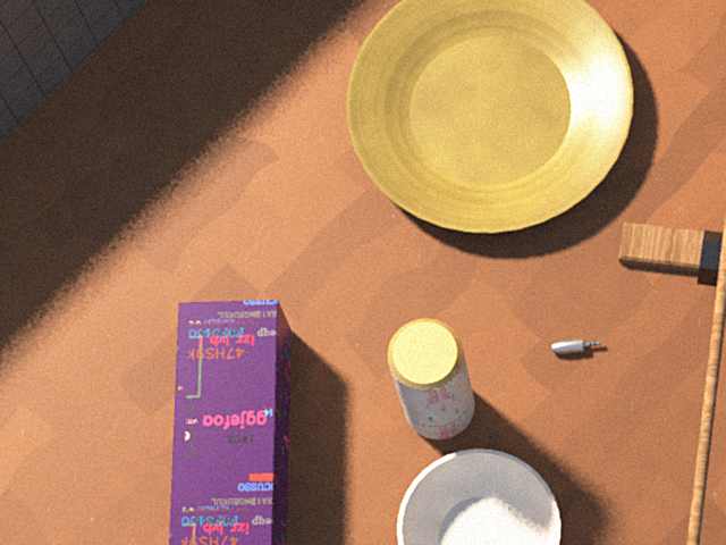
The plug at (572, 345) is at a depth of 5.4ft.
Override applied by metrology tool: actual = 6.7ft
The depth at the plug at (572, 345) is 6.7ft.
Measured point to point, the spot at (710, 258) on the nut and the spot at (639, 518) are 1ft apart.
